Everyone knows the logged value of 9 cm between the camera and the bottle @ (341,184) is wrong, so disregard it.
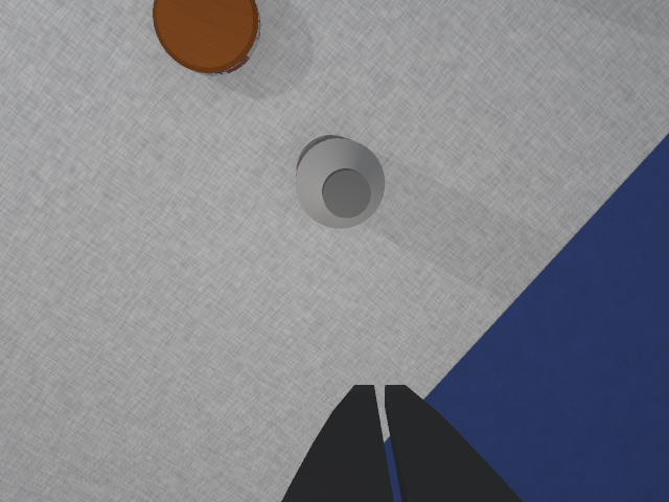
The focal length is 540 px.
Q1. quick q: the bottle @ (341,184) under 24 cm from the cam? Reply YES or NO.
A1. NO.

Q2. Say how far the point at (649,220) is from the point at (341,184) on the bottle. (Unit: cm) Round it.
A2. Approx. 133 cm.

